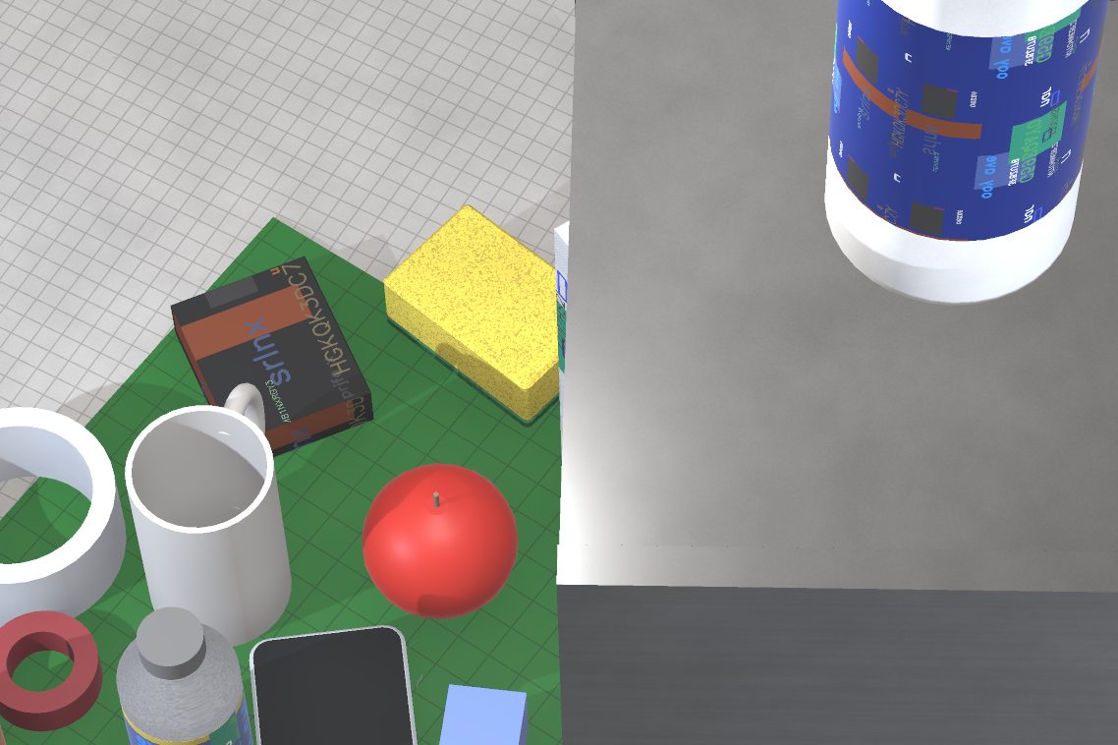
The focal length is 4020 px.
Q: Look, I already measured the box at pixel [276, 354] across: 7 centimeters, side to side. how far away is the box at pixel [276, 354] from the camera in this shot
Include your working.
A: Actual size ~ 7.0 cm, as given
Edges: (203, 394), (340, 330)
Size in pixels = sqrt((340 - 203)**2 + (394 - 330)**2) = 151 px
Distance from the camera = focal length * actual size / size in pixels = 4020 * 7.0 / 151 = 186.4 cm
